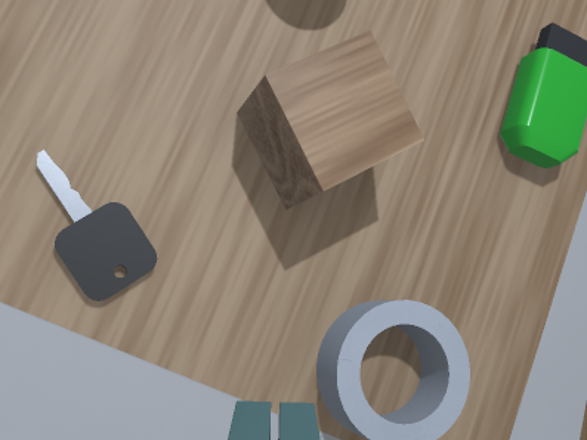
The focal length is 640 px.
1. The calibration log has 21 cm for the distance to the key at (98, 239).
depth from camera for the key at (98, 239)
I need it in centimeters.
21 cm.
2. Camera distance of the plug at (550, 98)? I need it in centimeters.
26 cm.
